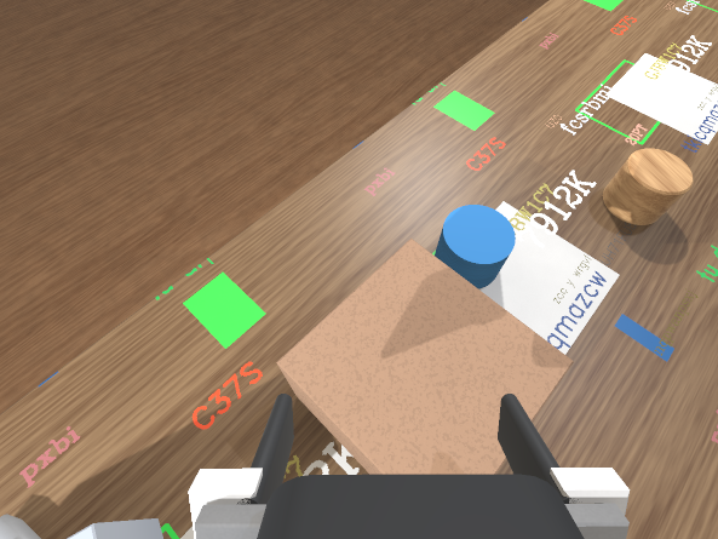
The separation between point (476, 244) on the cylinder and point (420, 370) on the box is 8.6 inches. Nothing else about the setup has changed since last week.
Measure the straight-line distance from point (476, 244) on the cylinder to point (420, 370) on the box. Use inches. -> 8.6
